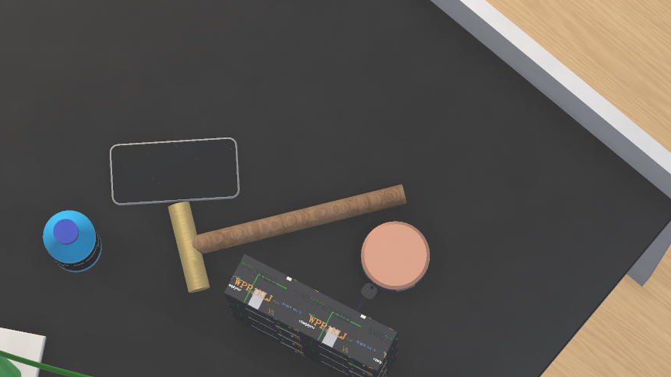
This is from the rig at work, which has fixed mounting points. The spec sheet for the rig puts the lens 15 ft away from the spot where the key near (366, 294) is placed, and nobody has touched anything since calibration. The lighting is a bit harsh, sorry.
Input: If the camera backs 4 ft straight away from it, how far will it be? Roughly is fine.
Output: 19 ft
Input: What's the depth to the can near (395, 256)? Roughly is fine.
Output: about 15 ft
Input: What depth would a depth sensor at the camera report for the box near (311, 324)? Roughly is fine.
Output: about 14 ft
